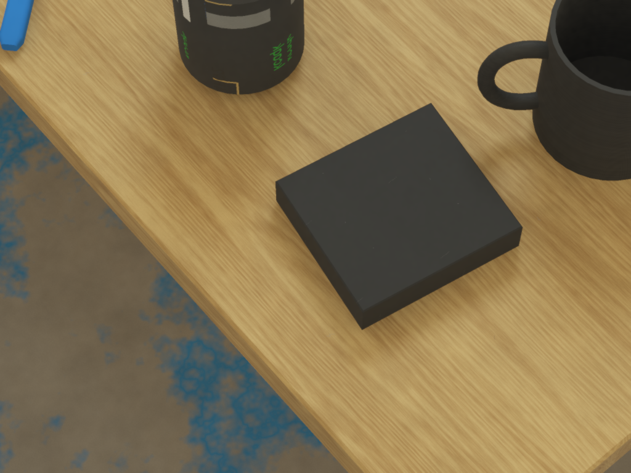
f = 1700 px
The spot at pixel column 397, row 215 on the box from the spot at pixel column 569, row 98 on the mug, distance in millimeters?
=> 114mm.
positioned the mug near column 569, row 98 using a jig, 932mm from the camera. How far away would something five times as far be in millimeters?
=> 4660mm.
